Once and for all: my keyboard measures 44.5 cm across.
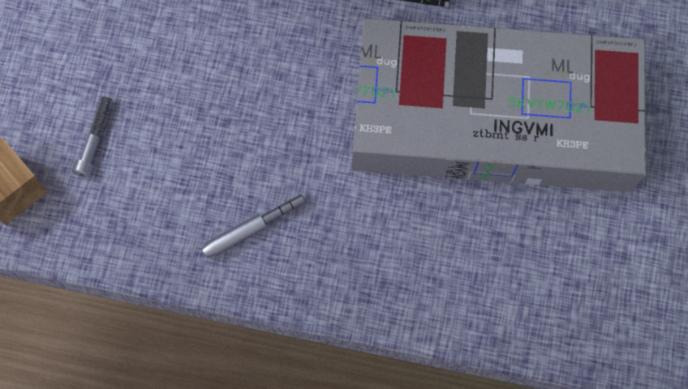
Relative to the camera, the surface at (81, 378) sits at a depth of 139.1 cm.
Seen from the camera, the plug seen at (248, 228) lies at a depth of 68.8 cm.
